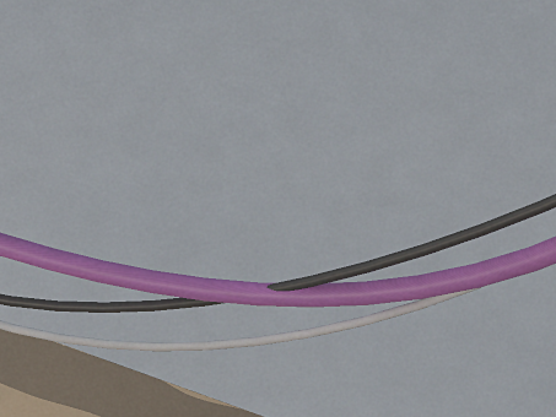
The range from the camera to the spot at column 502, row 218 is 55 cm.
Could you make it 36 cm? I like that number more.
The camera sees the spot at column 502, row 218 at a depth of 55 cm.
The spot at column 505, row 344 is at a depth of 197.6 cm.
